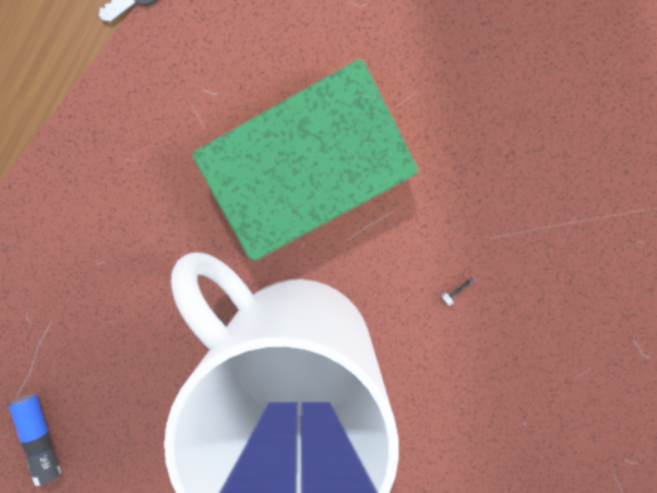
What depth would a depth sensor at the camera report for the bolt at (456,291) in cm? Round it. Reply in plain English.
Depth: 28 cm.
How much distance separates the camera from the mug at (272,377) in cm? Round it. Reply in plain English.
It's 28 cm away.
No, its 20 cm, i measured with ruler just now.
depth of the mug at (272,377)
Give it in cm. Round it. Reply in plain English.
20 cm from the camera.
